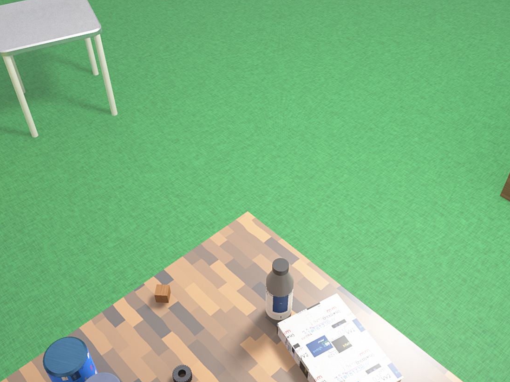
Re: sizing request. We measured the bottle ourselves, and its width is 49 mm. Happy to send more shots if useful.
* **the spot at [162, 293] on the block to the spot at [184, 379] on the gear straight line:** 184 mm
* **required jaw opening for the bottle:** 49 mm
